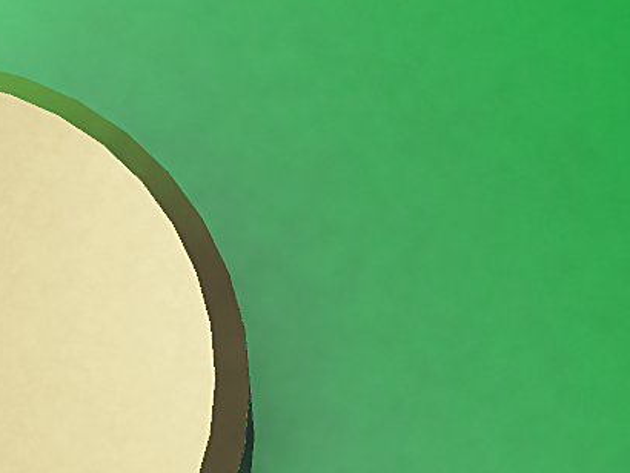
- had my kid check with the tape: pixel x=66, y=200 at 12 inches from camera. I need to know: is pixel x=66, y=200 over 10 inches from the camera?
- Yes
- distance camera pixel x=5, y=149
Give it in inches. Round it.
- Around 12 inches
